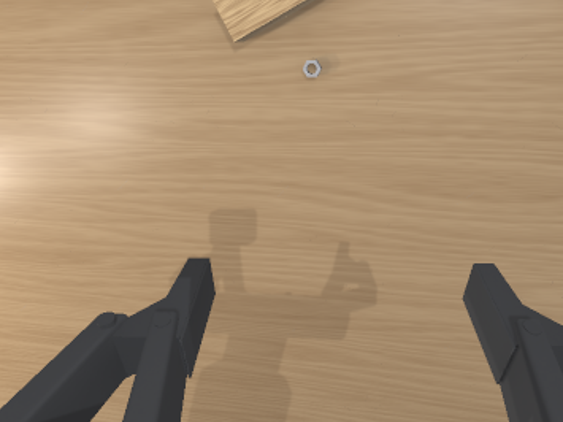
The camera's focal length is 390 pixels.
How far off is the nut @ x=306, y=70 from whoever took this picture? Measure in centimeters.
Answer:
Approx. 30.5 centimeters
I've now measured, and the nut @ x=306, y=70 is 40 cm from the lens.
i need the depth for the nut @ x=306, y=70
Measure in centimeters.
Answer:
40 centimeters
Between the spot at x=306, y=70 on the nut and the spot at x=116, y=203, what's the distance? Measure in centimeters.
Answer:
Approx. 30.7 centimeters
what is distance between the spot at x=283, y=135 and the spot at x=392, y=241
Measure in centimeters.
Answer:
Approx. 18.2 centimeters
